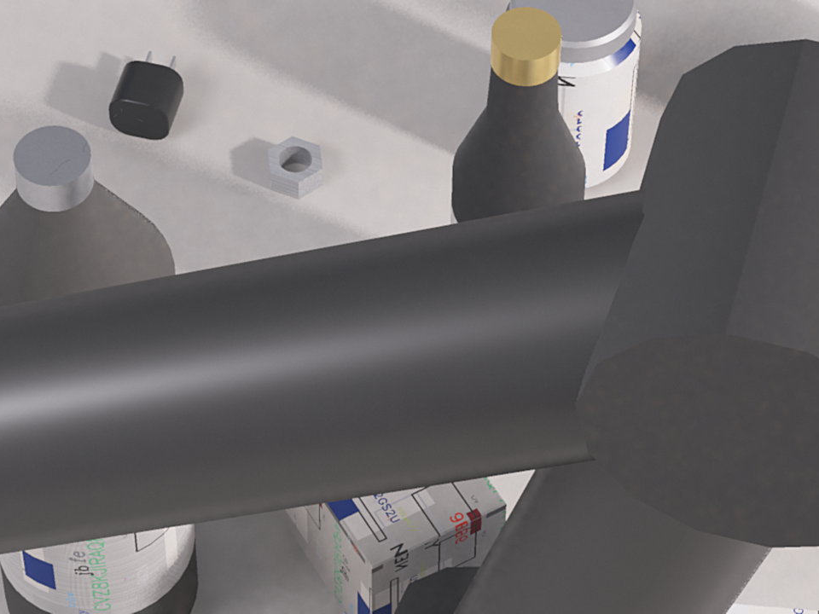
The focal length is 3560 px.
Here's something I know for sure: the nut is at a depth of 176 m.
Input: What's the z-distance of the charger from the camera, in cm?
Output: 176cm
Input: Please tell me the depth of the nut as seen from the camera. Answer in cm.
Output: 176 m can't be right. It looks like about 176cm.
